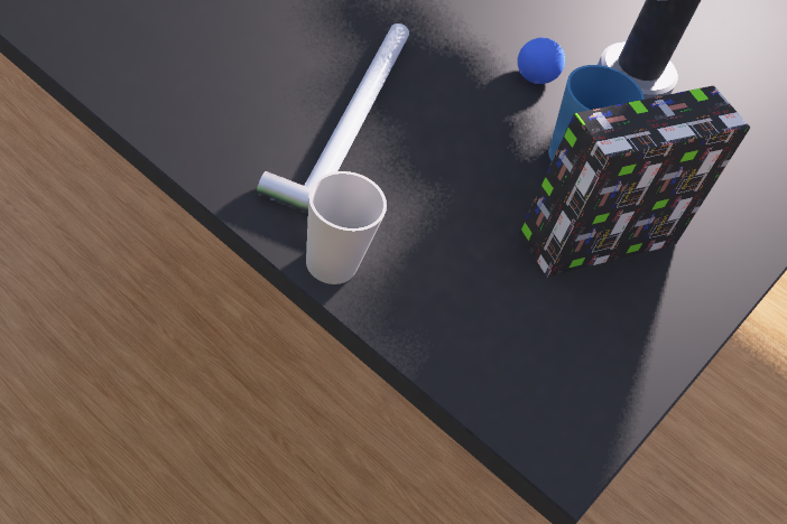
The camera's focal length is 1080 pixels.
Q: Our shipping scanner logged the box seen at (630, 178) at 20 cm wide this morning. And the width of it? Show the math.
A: Actual span ≈ 20.0 cm (your figure)
No estimate is needed, so the answer is 20.0 cm.
